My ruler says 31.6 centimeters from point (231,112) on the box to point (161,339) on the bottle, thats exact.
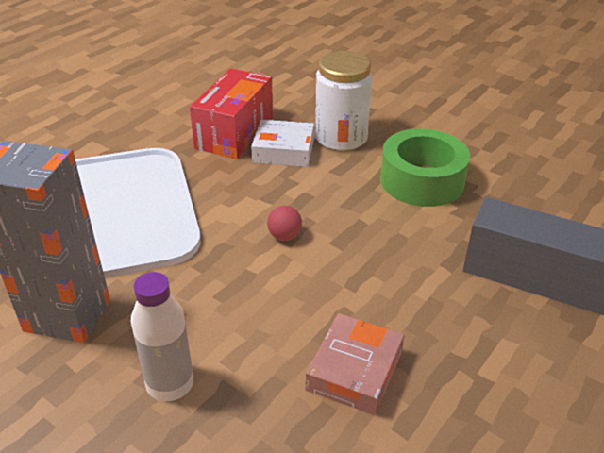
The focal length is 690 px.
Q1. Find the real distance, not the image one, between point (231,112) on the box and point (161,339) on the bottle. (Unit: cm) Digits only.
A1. 31.6

